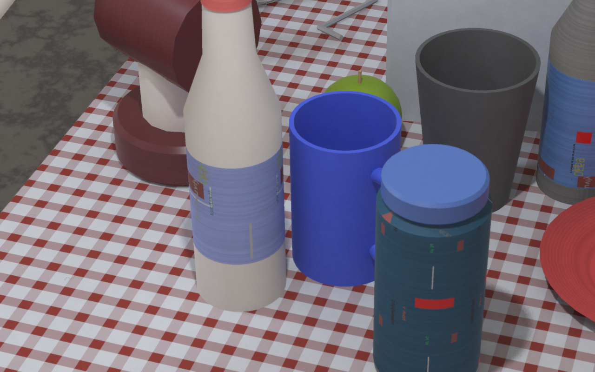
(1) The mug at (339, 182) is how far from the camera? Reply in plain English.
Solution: The mug at (339, 182) sits about 878 millimetres away.
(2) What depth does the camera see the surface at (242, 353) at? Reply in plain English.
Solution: That's 879 millimetres.
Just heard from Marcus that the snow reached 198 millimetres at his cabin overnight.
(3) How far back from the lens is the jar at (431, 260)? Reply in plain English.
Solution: 779 millimetres, roughly.
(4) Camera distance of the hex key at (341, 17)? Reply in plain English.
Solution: Close to 1212 millimetres.
